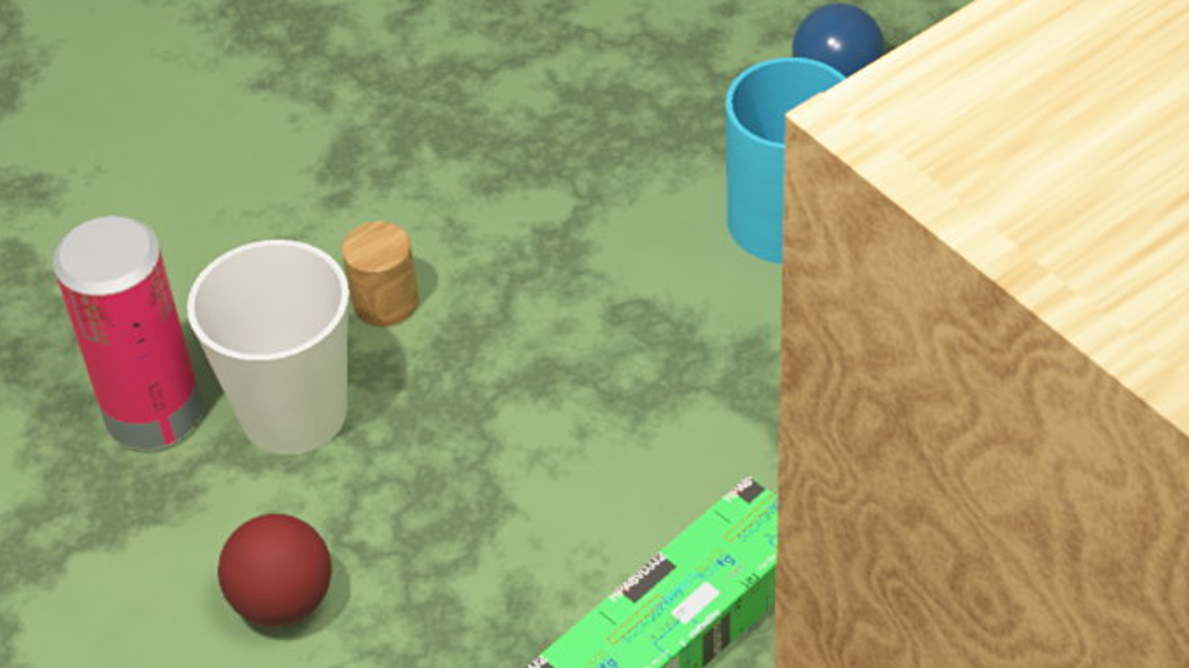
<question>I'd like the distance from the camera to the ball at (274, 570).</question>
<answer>116.6 cm</answer>
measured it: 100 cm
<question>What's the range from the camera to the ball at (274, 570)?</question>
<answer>100 cm</answer>
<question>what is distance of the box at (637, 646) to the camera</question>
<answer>98.8 cm</answer>
